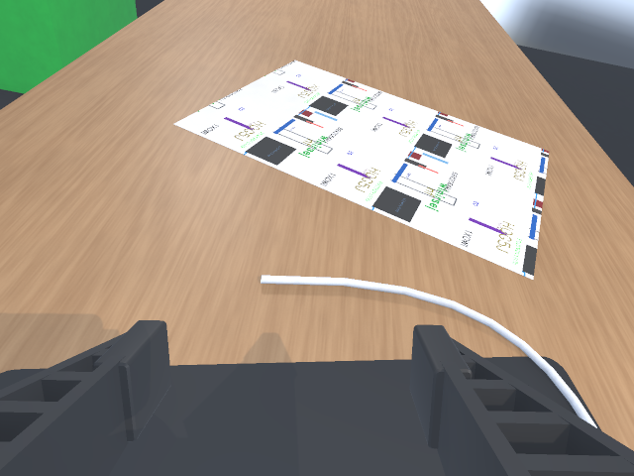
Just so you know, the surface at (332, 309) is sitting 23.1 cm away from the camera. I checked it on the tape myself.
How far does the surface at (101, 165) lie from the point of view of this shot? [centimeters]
29.1
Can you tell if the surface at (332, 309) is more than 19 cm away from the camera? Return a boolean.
True
